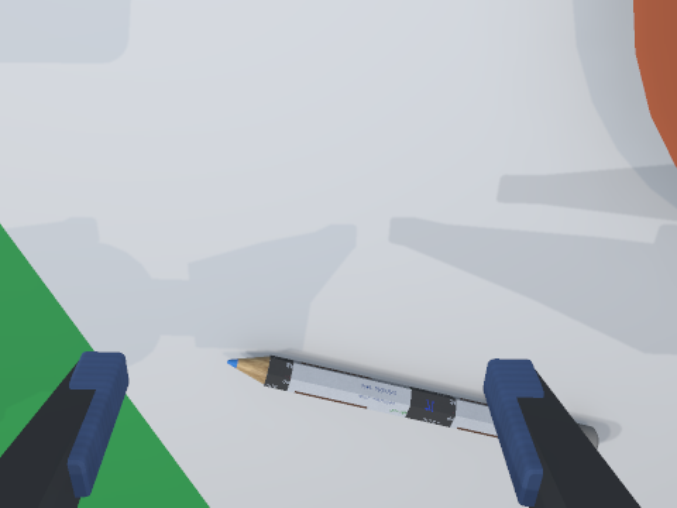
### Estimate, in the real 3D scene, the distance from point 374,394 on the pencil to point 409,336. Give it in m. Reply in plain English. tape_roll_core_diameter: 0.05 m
The direct distance between point 374,394 on the pencil and point 409,336 works out to 0.022 metres.

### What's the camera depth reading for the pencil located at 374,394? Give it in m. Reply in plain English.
The range from the camera to the pencil located at 374,394 is 0.215 metres.

